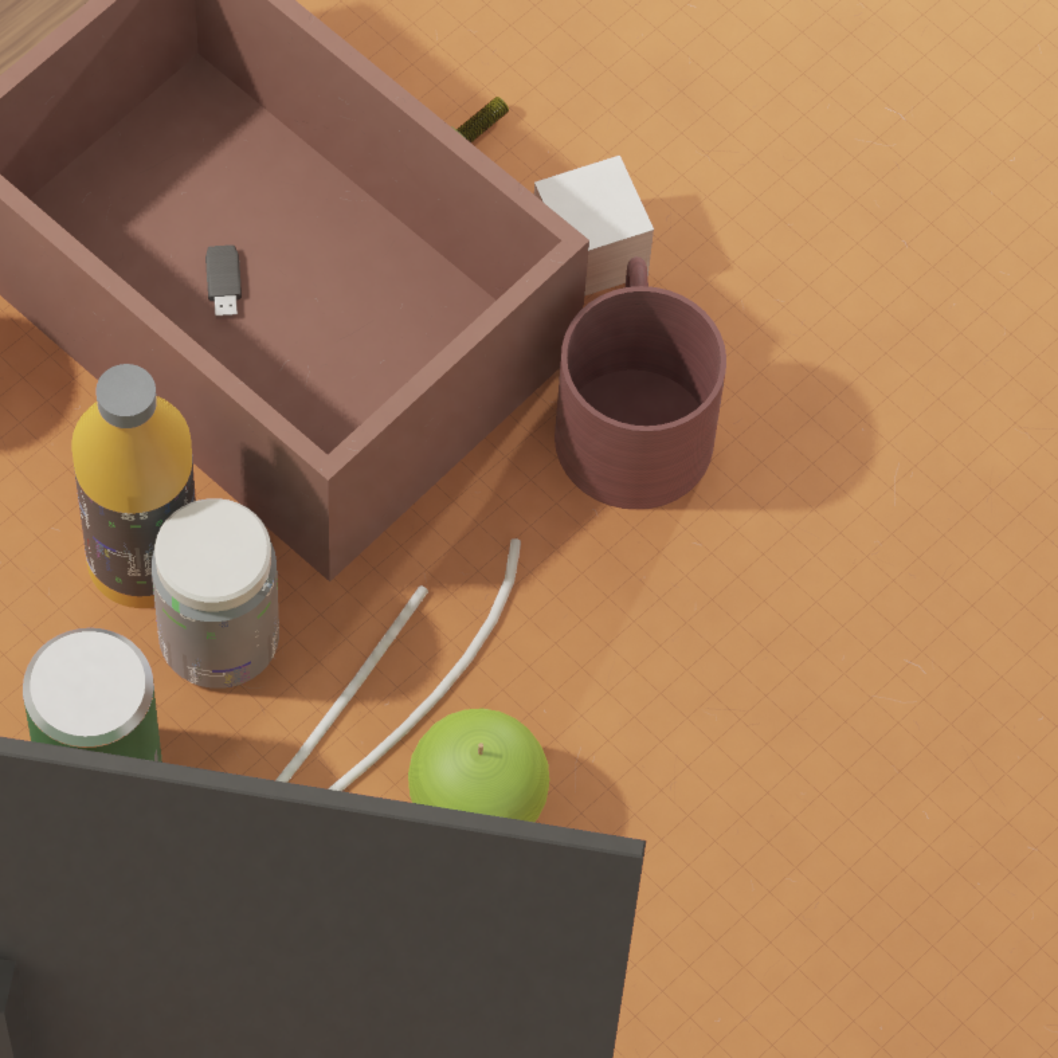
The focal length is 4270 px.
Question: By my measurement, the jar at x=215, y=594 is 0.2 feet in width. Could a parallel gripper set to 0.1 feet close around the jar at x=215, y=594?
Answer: no

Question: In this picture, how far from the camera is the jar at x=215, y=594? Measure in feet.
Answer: Depth: 6.9 feet.

